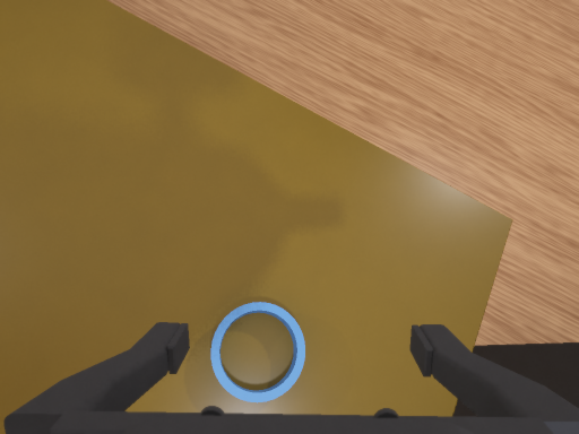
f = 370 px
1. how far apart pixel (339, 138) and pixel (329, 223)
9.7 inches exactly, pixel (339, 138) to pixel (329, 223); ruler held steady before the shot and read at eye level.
9.7 inches
